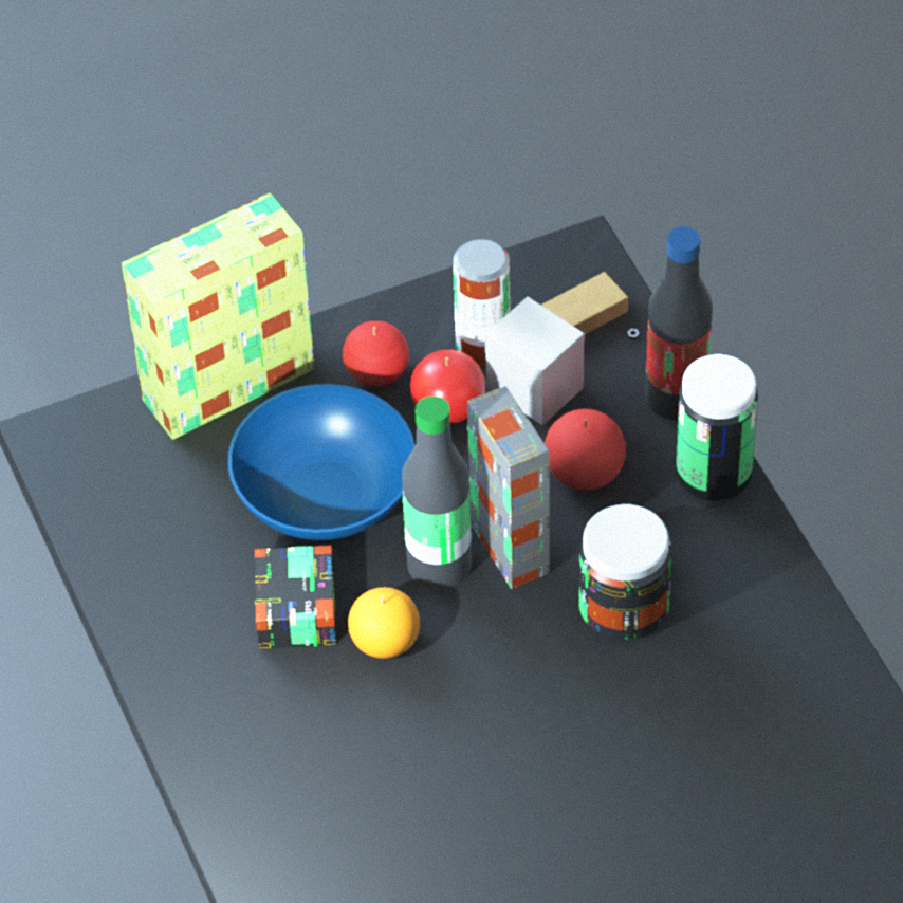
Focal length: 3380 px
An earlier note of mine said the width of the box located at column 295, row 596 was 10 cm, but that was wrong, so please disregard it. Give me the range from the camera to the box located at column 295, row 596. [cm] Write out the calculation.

True span: about 7.0 cm
Endpoints: (256, 598), (333, 595)
Span in the image = sqrt((333 - 256)^2 + (598 - 595)^2) = 77 px
Distance from the camera = focal length * true span / span in the image = 3380 * 7.0 / 77 = 307.3 cm
